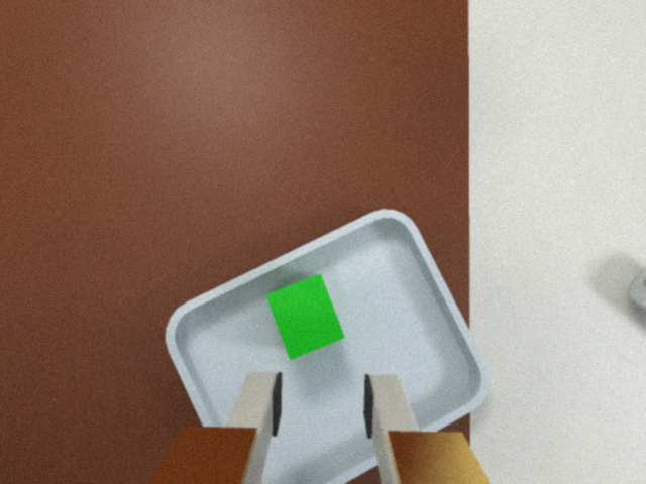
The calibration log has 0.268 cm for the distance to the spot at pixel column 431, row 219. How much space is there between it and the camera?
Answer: That 0.268 cm doesn't fit this picture. I'd estimate 0.268 m.
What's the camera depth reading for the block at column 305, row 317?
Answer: 0.217 m
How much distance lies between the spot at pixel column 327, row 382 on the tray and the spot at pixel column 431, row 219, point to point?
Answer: 0.121 m
